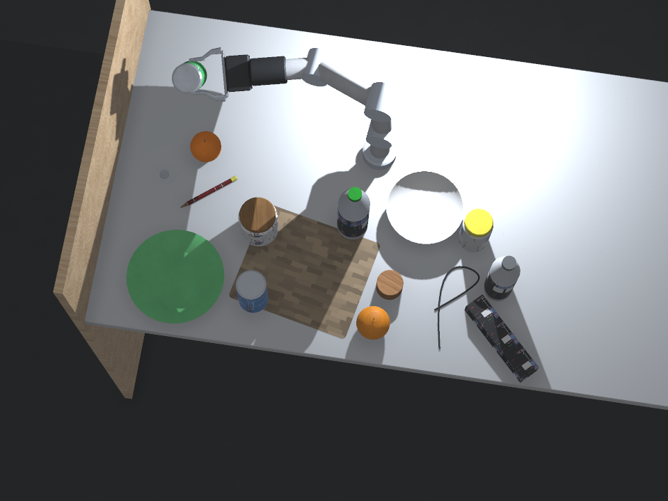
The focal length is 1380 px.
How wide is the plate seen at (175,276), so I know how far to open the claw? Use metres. 0.22 m.
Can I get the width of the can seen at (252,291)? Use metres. 0.06 m.
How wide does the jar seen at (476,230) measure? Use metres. 0.07 m.
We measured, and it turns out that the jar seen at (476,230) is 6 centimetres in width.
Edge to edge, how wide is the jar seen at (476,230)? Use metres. 0.06 m.
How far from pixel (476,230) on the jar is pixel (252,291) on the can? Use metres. 0.47 m.
